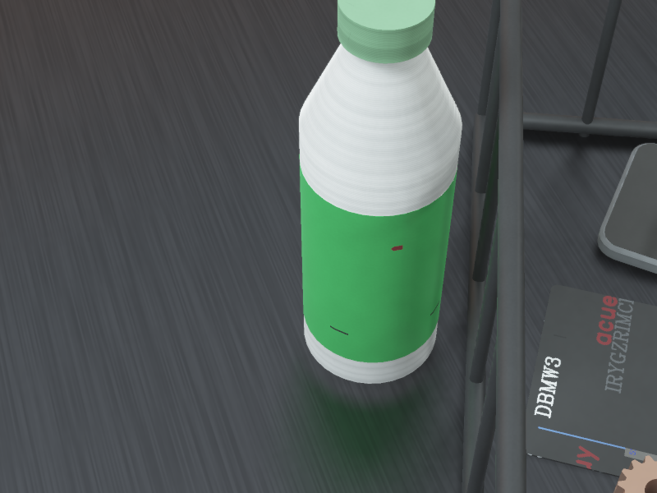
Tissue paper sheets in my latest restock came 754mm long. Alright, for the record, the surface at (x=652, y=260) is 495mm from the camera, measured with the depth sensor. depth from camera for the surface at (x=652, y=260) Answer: 495mm.
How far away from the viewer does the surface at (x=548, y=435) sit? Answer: 447mm.
